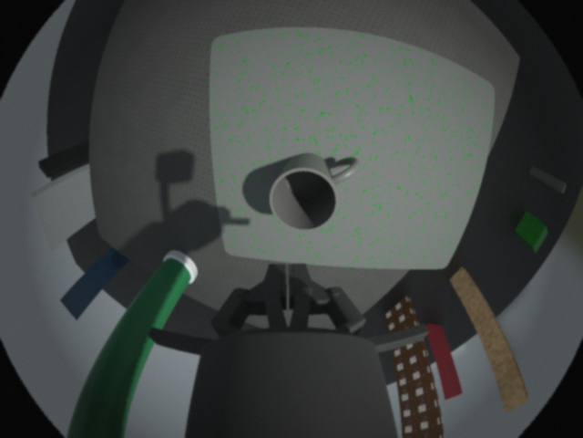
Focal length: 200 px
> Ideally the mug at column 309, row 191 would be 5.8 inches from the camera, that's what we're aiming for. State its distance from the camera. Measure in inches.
Roughly 11.4 inches.
